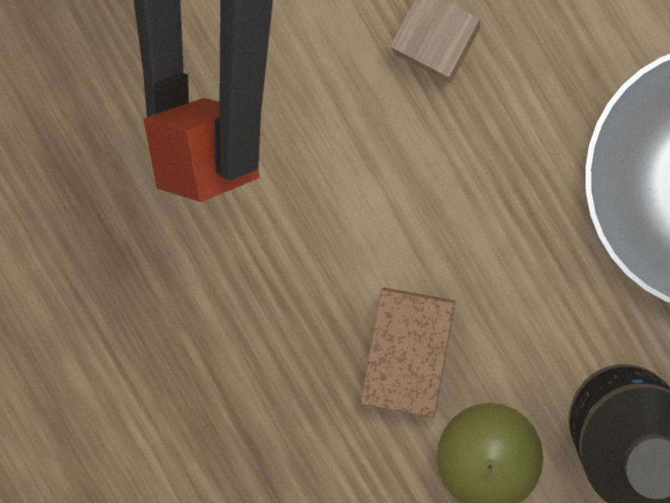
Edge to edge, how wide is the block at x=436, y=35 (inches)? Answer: approximately 1.7 inches
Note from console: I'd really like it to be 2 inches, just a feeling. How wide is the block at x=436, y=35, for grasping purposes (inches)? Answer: approximately 1.7 inches
